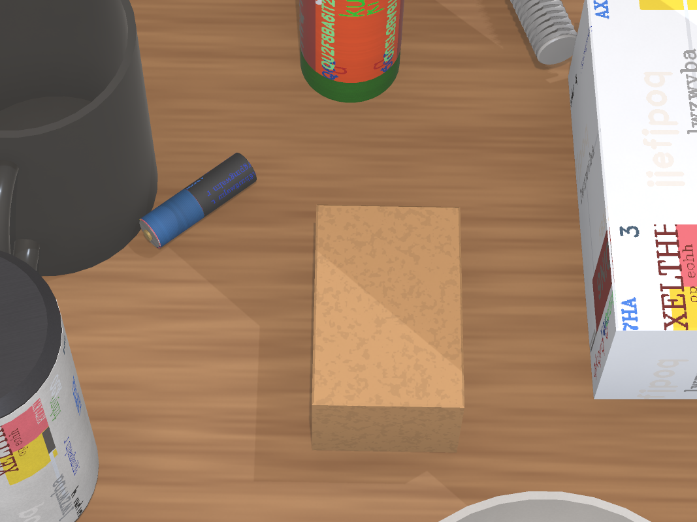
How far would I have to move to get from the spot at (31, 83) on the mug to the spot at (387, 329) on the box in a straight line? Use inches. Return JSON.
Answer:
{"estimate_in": 7.7}
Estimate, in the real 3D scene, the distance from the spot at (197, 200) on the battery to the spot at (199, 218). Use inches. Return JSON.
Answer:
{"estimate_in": 0.3}
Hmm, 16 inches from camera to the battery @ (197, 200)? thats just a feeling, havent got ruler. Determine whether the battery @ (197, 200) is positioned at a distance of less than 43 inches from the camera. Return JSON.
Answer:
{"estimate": true}
